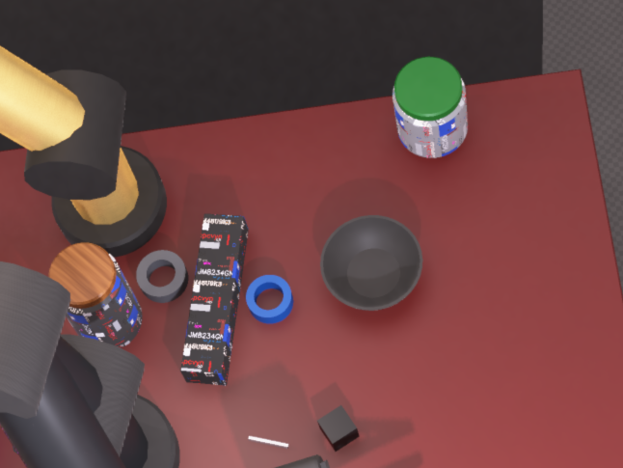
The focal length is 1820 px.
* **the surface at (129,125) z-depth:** 2.76 meters
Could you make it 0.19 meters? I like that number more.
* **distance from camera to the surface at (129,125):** 2.76 meters
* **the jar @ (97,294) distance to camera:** 1.84 meters
